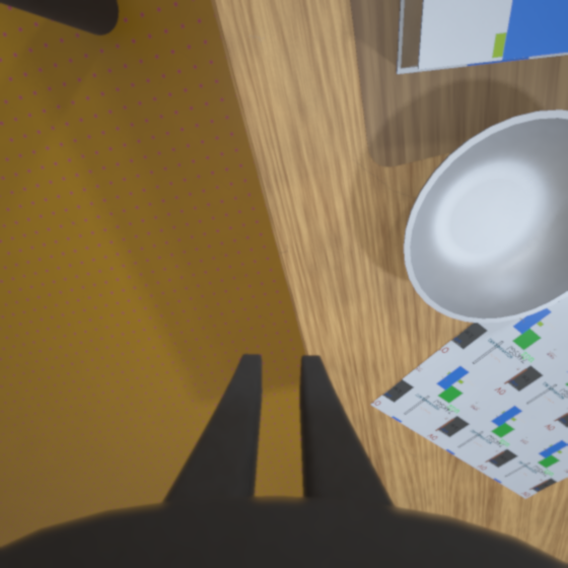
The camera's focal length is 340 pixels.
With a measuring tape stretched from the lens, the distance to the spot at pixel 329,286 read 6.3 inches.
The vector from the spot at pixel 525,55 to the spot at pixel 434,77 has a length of 1.1 inches.
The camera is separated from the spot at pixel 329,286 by 6.3 inches.
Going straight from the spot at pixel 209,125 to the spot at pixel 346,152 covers 18.1 inches.
